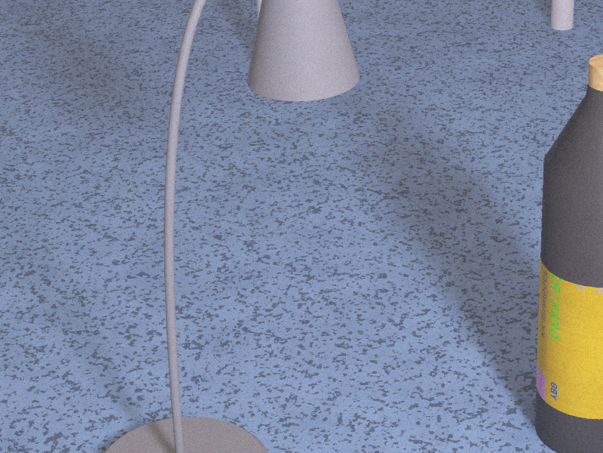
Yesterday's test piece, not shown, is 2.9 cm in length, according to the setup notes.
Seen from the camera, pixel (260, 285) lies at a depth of 144.3 cm.
